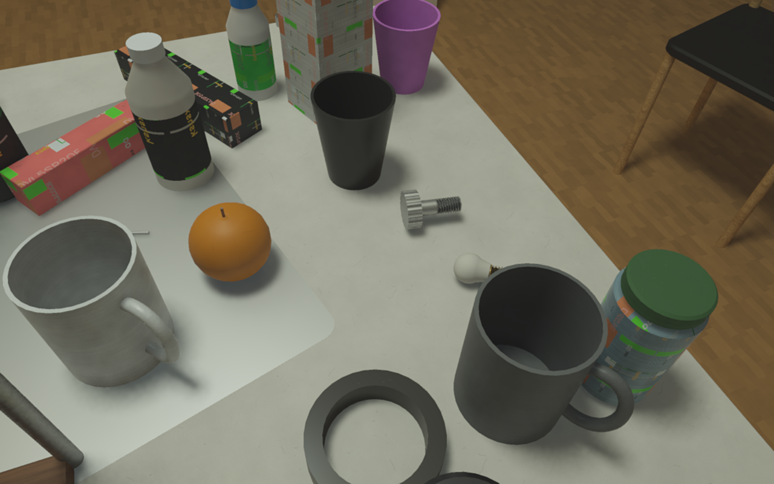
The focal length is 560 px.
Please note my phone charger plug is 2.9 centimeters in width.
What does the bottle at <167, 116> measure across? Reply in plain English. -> The physical width of the bottle at <167, 116> comes out to 6 centimeters.
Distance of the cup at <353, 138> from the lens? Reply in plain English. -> Measured from the camera, the cup at <353, 138> is 53.6 centimeters away.
